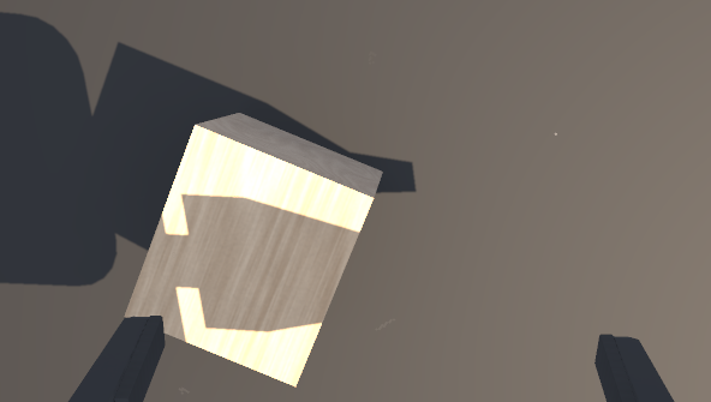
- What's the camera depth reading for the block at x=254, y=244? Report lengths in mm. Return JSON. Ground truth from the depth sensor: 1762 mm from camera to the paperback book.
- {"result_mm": 192}
